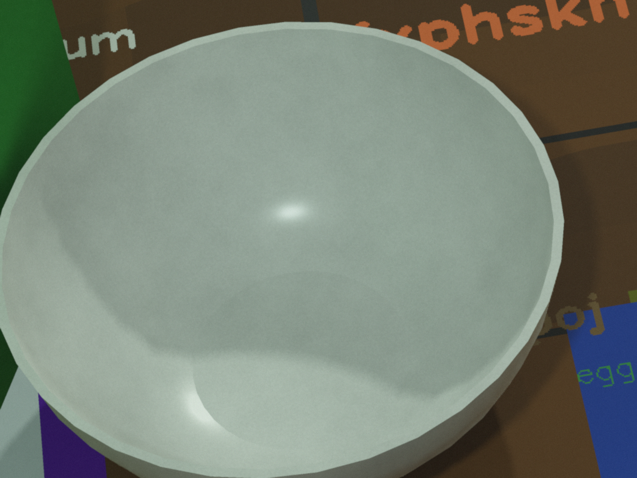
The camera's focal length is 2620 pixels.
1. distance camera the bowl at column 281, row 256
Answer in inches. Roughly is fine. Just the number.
34
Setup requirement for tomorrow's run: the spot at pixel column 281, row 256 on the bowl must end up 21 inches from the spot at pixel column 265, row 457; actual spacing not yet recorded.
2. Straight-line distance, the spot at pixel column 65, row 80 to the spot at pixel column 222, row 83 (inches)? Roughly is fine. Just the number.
2
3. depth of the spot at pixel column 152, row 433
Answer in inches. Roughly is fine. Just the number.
32
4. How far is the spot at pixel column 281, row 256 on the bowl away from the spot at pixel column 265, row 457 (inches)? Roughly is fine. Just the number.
3
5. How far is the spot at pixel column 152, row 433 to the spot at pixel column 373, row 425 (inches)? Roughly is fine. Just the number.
3
